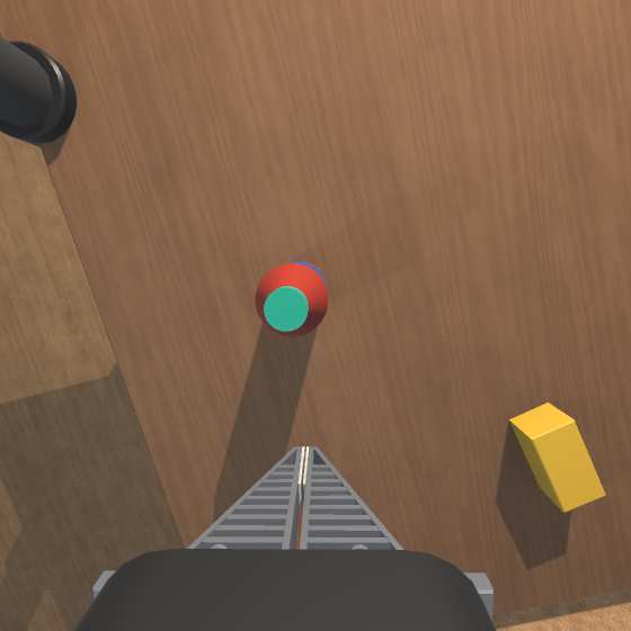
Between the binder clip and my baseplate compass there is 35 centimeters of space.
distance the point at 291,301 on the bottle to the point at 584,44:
40.2 centimeters
